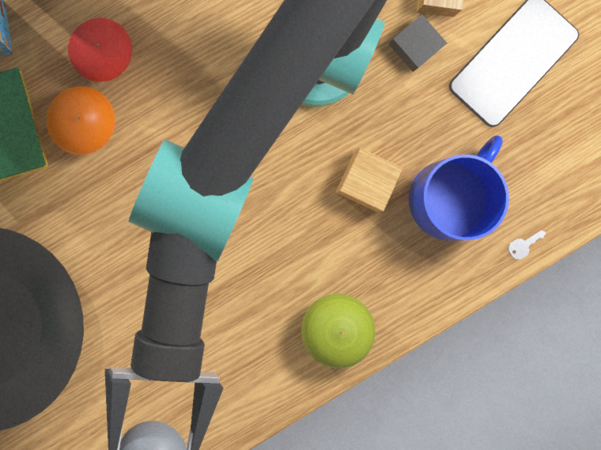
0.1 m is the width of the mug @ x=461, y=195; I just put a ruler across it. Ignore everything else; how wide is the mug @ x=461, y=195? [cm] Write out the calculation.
Real size: about 10.0 cm (from the question)
There's nothing to calculate: the width is 10.0 cm.
